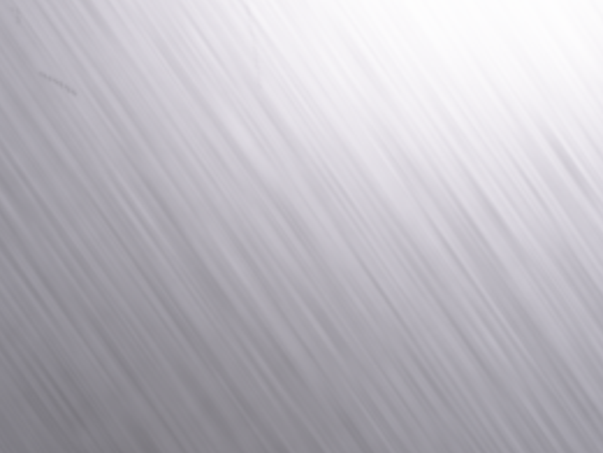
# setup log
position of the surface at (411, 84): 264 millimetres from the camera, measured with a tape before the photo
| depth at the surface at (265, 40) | 259 millimetres |
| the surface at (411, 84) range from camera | 264 millimetres |
